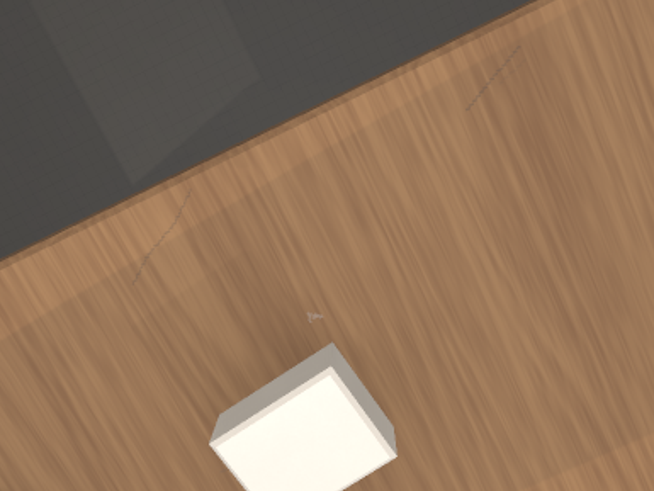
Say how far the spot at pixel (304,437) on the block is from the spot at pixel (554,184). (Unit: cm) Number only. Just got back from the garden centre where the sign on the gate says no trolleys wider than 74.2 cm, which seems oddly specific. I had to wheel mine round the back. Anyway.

9.7

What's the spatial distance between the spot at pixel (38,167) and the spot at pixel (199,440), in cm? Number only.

82.5

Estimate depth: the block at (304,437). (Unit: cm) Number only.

21.7

